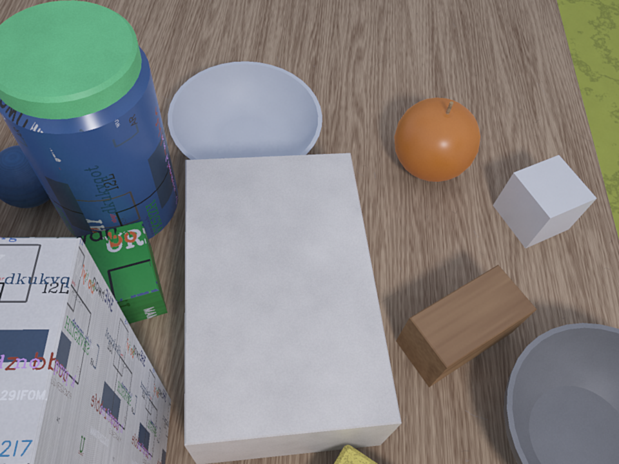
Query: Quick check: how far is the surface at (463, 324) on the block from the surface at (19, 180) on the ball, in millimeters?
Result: 292mm
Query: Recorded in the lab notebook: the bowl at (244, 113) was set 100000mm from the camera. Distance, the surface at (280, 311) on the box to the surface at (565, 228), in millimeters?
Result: 235mm
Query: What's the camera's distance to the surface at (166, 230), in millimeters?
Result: 388mm
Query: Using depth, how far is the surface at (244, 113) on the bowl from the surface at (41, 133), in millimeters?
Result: 195mm
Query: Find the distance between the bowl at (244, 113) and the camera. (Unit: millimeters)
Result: 100000mm can't be right. It looks like about 444mm.
